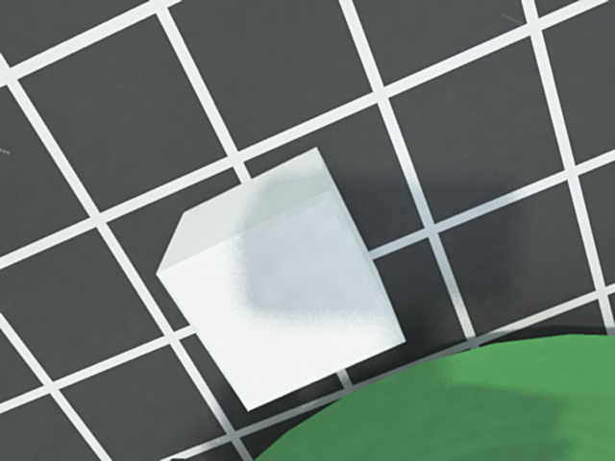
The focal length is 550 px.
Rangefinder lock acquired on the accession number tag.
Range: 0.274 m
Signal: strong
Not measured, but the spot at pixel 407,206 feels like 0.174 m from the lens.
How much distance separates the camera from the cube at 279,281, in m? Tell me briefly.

The cube at 279,281 is at a depth of 0.126 m.

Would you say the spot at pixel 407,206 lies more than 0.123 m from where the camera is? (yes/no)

Yes

